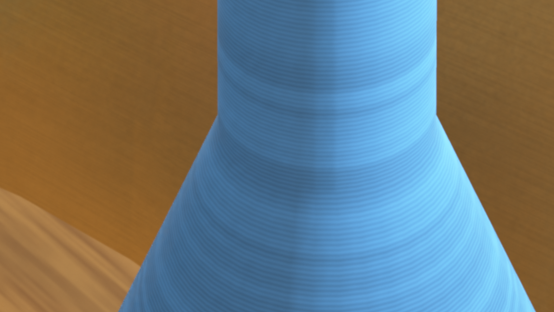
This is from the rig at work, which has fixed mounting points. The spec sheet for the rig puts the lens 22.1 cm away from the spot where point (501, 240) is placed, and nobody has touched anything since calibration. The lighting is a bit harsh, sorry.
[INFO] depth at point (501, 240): 22.1 cm.
